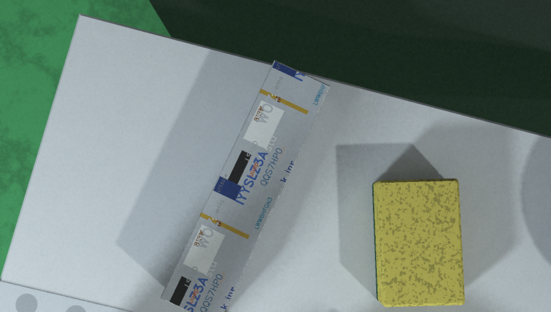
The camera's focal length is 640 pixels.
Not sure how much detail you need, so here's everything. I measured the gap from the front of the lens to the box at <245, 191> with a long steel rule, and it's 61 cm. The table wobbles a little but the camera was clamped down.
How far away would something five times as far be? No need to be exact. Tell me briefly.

That comes to 305 cm.

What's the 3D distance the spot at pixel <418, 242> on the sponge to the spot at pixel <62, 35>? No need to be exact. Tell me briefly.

Straight line: 146 cm.

